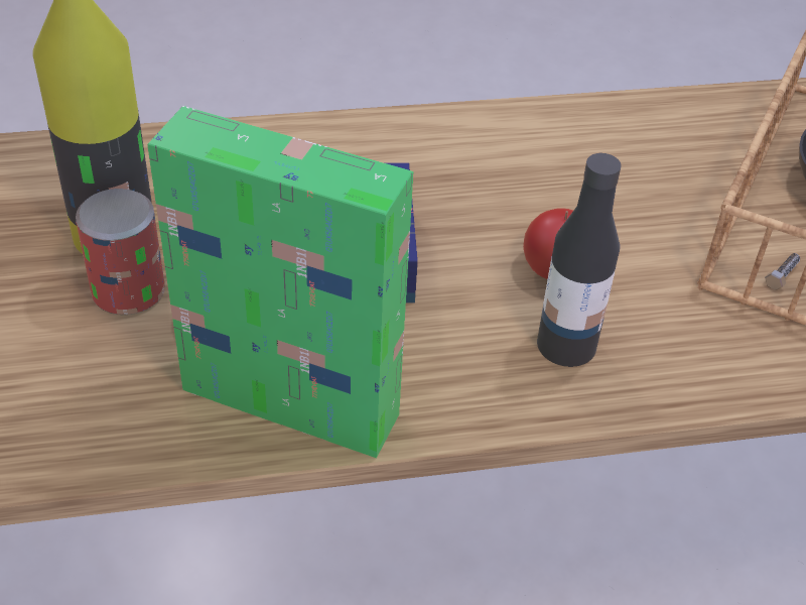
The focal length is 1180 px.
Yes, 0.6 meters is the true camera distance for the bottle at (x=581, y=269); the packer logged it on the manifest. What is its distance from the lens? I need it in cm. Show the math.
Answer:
Distance from the camera = 60.0 cm (from the question)
There's nothing to calculate: the depth is 60.0 cm.
